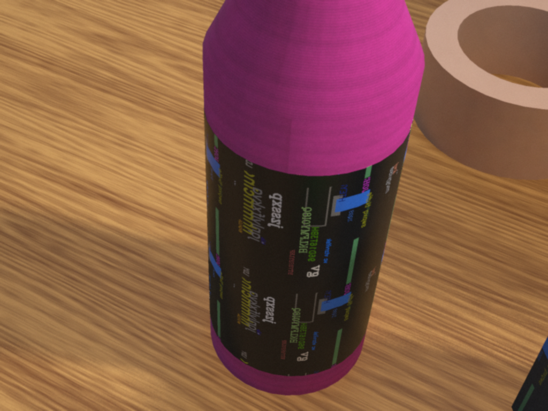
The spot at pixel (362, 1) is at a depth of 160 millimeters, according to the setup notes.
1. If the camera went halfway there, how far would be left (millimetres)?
It works out to 80 millimeters.
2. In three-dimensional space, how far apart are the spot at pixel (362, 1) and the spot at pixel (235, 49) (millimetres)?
29 millimeters
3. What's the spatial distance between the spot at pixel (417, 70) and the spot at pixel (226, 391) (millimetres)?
124 millimeters
